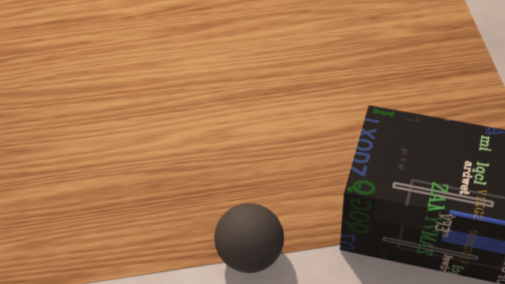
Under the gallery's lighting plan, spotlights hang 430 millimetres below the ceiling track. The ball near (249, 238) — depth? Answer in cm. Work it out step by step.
Actual size ≈ 4.1 cm
Edges: (214, 237), (283, 237)
Apparent size = 283 - 214 = 69 px
Focal length ≈ 740 px
Depth = focal length · actual size / apparent size = 740 · 4.1 / 69 = 44.0 cm
